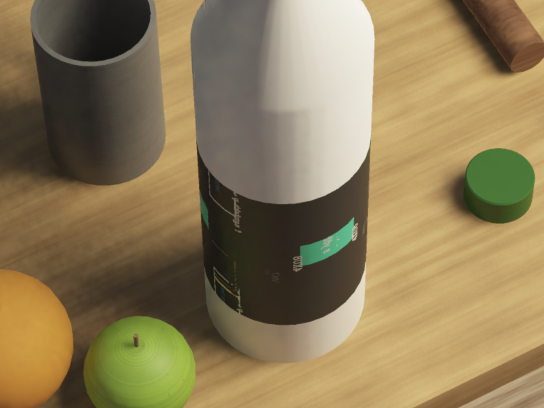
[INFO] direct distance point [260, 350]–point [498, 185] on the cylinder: 16.8 cm
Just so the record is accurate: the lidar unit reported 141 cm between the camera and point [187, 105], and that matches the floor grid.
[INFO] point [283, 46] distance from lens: 111 cm
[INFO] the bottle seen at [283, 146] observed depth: 114.8 cm
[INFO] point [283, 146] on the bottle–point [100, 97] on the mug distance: 19.1 cm
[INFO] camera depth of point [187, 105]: 141 cm
